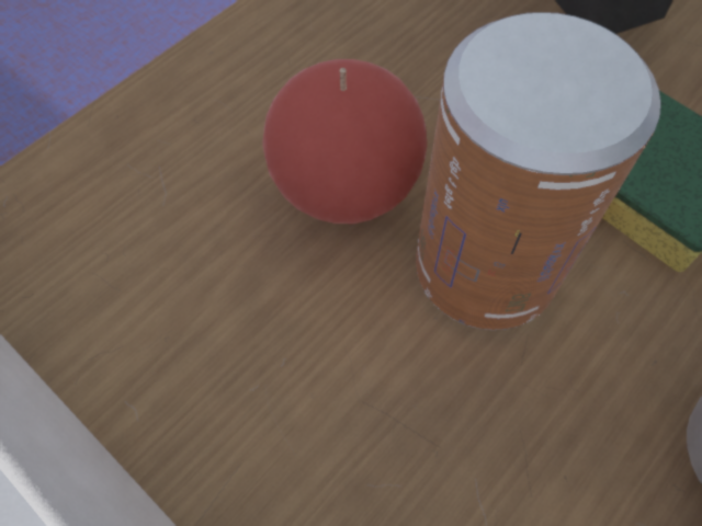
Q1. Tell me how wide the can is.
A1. 6cm wide.

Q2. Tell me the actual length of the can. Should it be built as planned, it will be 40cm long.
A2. It's about 13cm long.

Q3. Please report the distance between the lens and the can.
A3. Roughly 18cm from the viewpoint.

